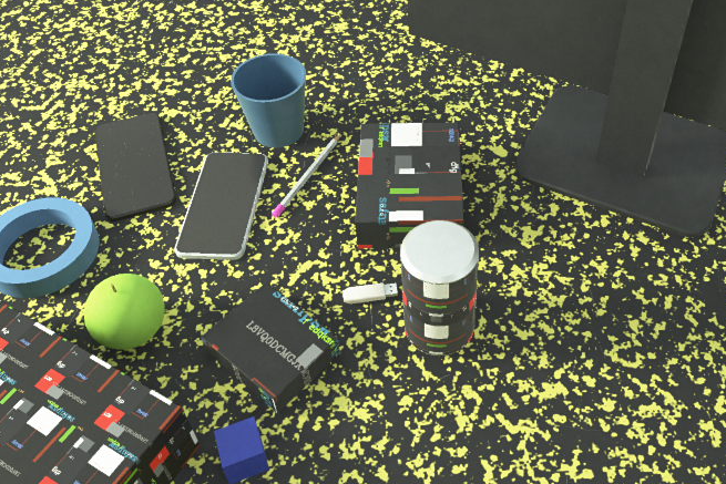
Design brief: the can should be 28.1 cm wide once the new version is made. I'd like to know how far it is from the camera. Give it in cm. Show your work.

Real span ≈ 6.2 cm
Edges: (402, 287), (476, 287)
Span in pixels = 476 - 402 = 74 px
Focal length ≈ 820 px
Depth = focal length * real span / span in pixels = 820 * 6.2 / 74 = 68.7 cm
